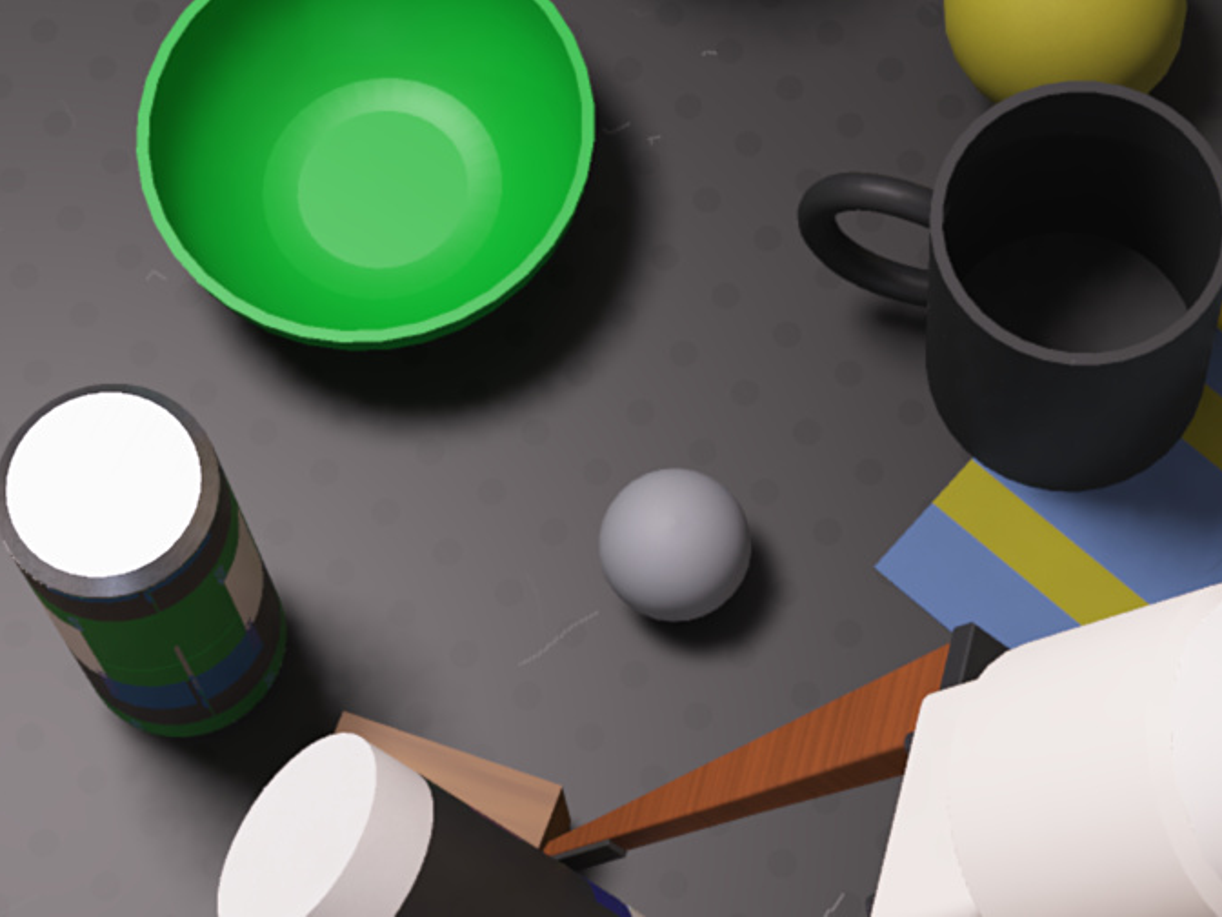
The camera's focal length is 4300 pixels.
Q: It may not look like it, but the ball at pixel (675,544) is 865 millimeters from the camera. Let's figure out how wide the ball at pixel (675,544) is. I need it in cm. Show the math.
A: Distance ~ 86.5 cm (as stated)
Edges: (621, 598), (728, 491)
Apparent size = sqrt((728 - 621)**2 + (598 - 491)**2) = 151 px
Physical size = distance * apparent size / focal length = 86.5 * 151 / 4300 = 3.0 cm
